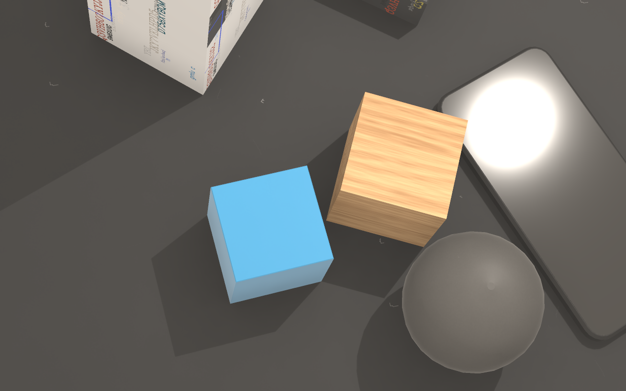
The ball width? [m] 0.065
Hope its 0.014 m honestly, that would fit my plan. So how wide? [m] 0.065
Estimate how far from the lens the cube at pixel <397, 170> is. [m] 0.561
